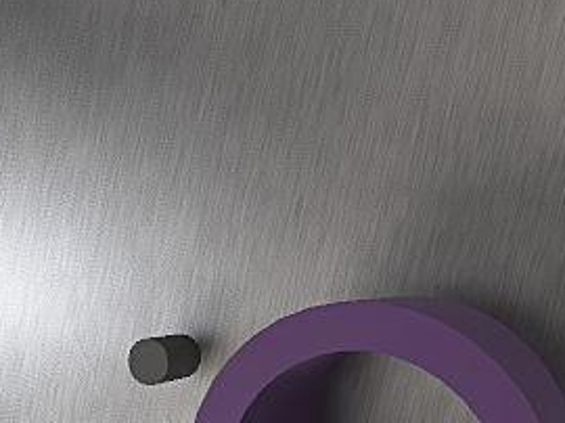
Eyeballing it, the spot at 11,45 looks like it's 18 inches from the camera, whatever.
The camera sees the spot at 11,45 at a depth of 11.6 inches.
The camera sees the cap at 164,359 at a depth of 9.1 inches.
